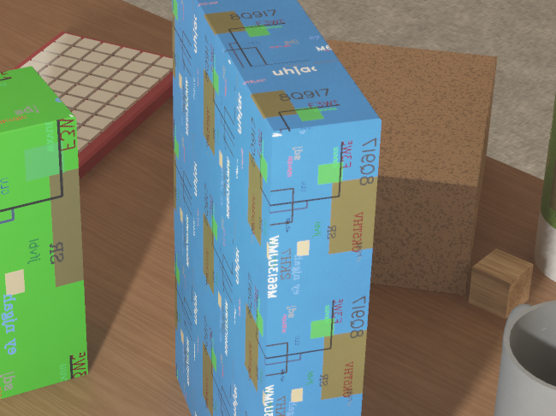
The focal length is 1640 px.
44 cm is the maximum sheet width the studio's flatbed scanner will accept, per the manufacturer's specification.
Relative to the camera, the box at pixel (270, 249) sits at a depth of 75.9 cm.
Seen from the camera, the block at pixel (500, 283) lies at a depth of 108.3 cm.
